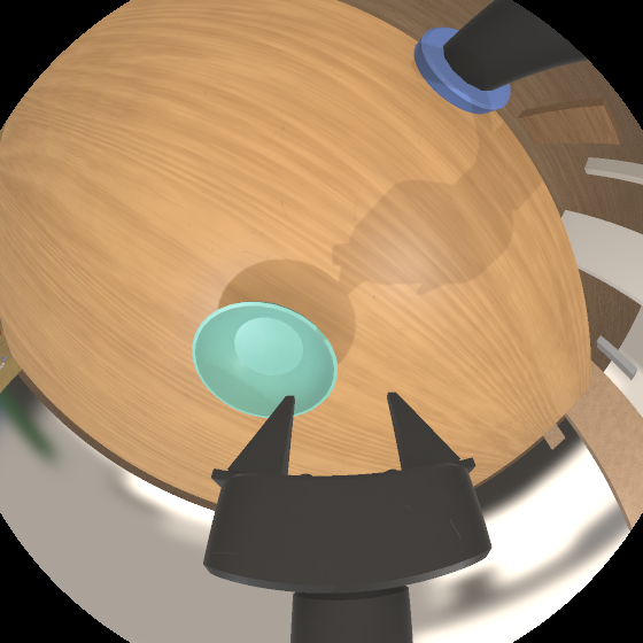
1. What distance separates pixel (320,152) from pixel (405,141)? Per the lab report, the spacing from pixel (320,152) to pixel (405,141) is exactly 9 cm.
9 cm
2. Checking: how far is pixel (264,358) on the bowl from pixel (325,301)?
about 11.1 cm
